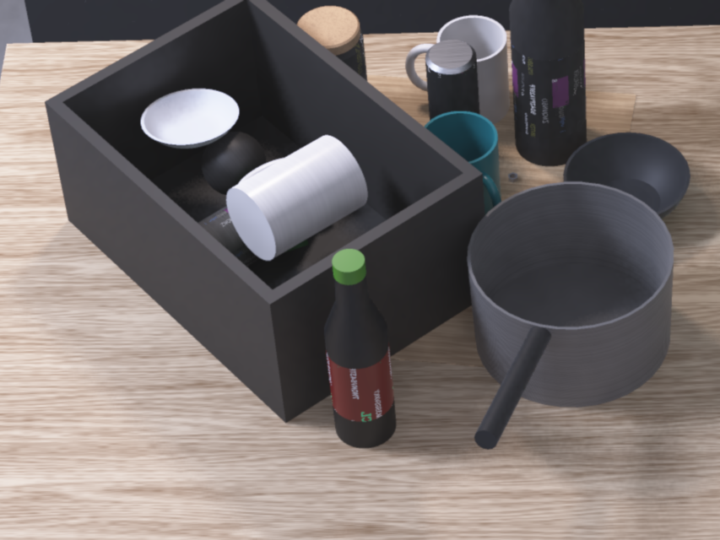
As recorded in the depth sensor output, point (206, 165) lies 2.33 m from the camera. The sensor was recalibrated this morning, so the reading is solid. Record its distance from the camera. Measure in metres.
2.33 m
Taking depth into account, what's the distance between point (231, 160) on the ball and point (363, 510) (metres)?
about 0.32 m
